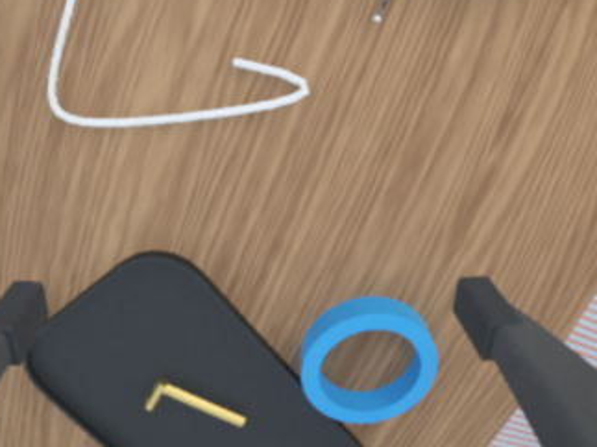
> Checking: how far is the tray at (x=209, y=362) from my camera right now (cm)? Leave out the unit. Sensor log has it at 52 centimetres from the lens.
52
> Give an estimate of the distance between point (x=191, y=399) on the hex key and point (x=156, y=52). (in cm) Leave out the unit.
33.9
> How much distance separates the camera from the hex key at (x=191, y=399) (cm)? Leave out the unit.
52.6
